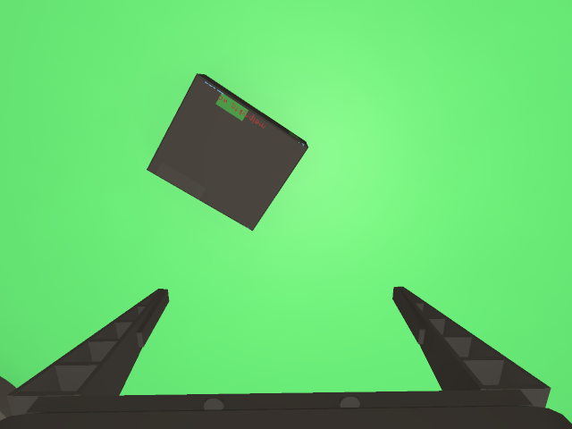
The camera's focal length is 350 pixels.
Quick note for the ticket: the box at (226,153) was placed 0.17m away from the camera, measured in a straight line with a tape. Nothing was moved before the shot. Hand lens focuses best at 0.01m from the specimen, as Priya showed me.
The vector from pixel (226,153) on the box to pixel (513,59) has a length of 0.15m.
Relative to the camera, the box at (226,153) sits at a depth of 0.17m.
